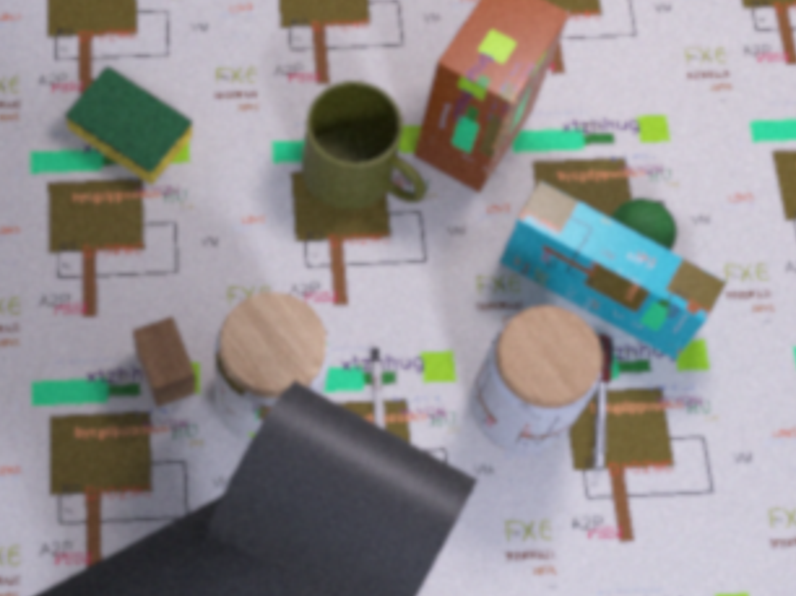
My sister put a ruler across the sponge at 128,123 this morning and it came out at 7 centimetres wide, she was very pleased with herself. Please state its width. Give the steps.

Physical span = 7.0 cm (from the question)
No estimate is needed, so the answer is 7.0 cm.
